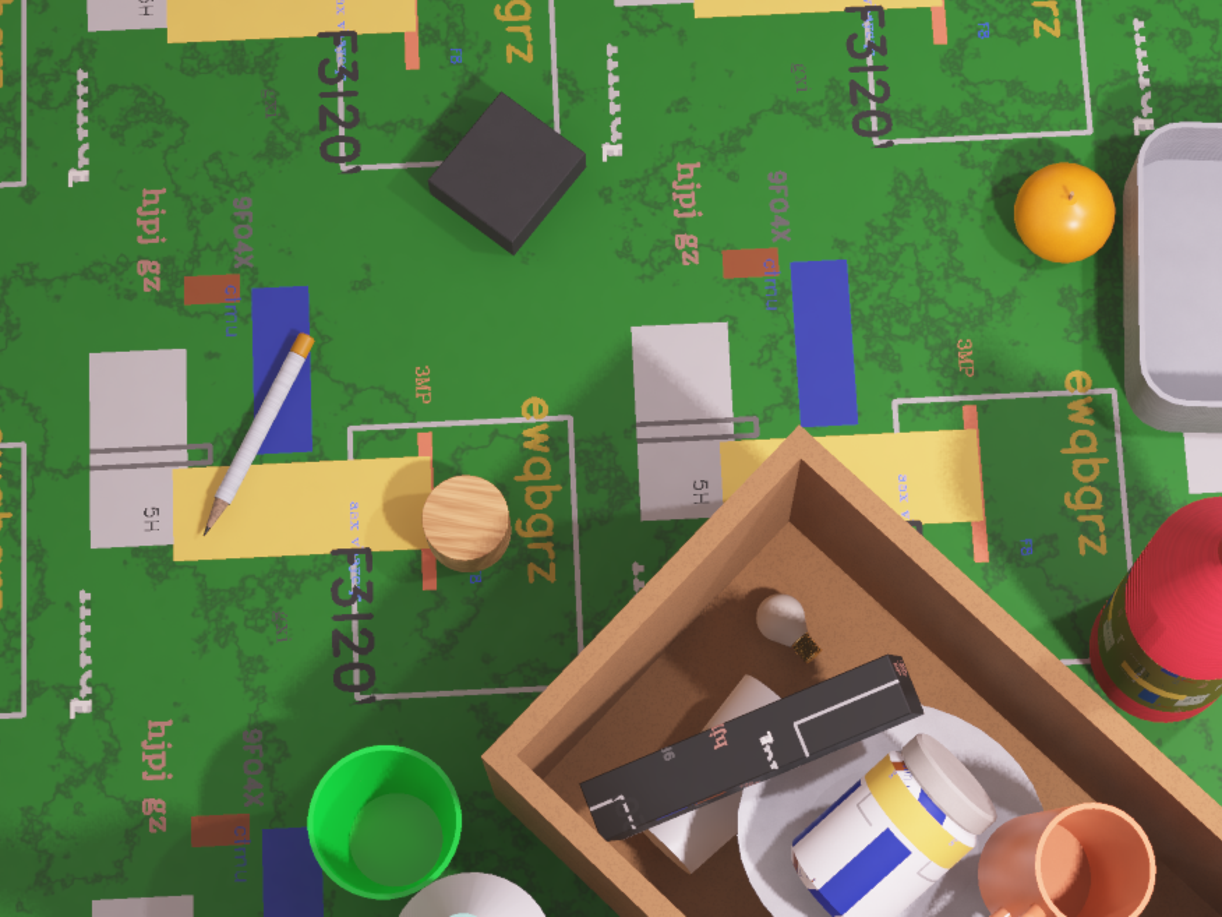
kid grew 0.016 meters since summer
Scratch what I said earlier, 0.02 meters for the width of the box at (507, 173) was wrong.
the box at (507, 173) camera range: 2.03 meters.
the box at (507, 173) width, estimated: 0.07 meters.
